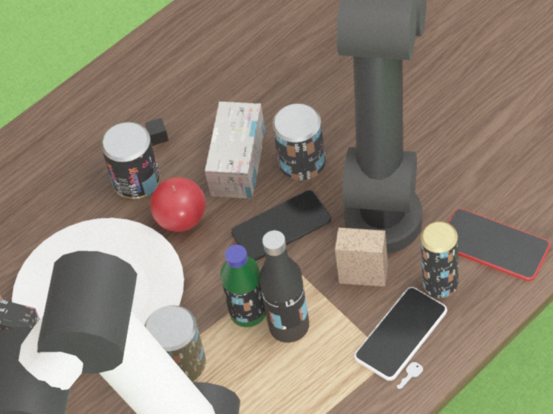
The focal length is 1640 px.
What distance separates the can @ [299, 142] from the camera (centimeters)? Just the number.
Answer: 249
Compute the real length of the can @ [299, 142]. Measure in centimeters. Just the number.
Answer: 12
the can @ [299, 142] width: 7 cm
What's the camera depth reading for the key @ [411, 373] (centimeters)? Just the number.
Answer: 229
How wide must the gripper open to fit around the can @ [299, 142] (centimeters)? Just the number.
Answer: 7
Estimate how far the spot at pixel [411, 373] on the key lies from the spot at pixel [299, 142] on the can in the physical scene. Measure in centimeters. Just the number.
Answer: 38
